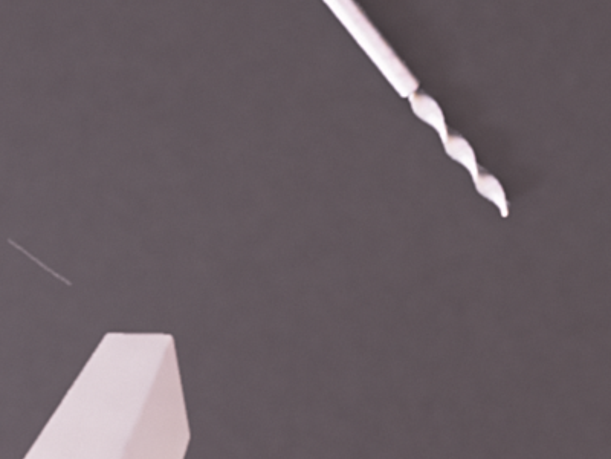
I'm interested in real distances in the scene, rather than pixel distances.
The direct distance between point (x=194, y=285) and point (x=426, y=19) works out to 94 millimeters.
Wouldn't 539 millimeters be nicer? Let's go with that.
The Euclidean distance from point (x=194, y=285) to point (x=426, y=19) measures 94 millimeters.
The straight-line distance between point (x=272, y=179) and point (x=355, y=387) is 73 millimeters.
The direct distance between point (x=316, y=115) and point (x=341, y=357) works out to 76 millimeters.
